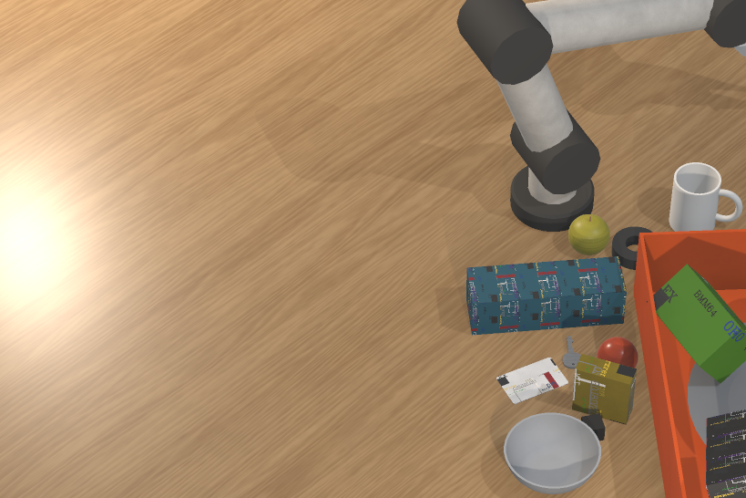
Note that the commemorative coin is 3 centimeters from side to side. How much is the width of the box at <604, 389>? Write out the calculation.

Distance ≈ 283.6 cm
Endpoints: (574, 381), (633, 397)
Span in the image = √((633 − 574)² + (397 − 381)²) = 61 px
Focal length ≈ 2120 px
Actual span = distance × span in the image / focal length = 283.6 × 61 / 2120 = 8.2 cm
